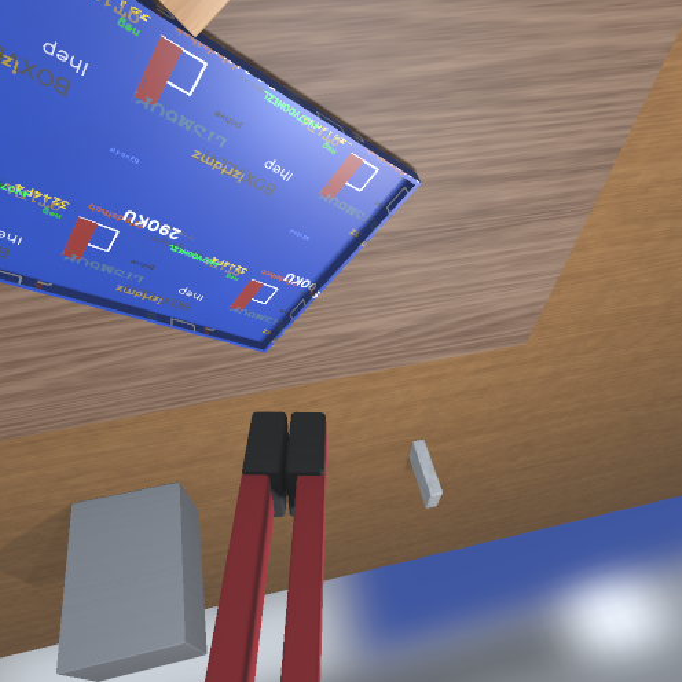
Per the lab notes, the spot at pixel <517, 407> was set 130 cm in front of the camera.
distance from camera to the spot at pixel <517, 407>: 130 cm
